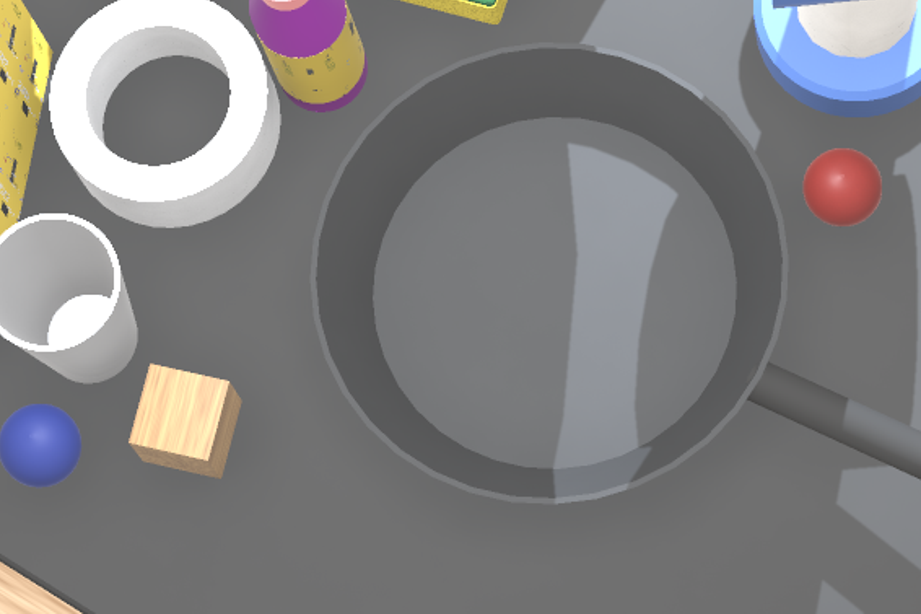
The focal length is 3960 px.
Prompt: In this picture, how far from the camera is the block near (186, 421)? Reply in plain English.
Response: 1.99 metres.

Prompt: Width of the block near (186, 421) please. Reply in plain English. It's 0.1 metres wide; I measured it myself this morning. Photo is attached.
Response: The stated value is 0.1 metres.

